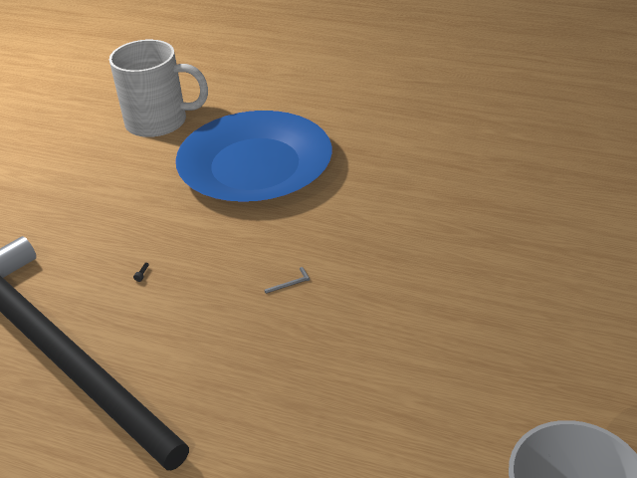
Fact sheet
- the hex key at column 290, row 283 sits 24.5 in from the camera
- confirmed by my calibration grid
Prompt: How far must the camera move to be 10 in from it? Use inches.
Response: It works out to 14.5 in.

